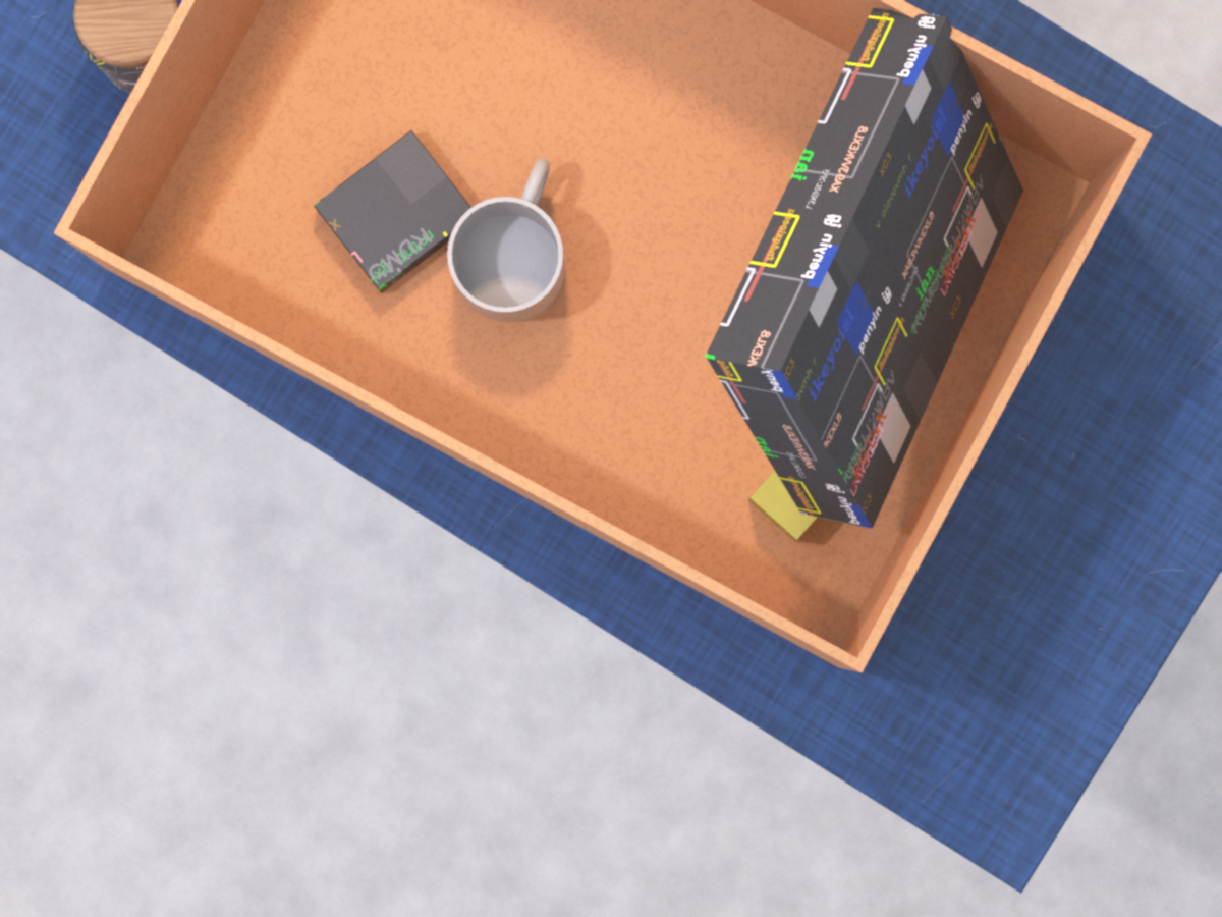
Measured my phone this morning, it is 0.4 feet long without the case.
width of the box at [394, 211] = 0.3 feet
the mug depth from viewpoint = 7.7 feet
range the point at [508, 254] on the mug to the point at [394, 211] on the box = 0.3 feet
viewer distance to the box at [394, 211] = 7.6 feet
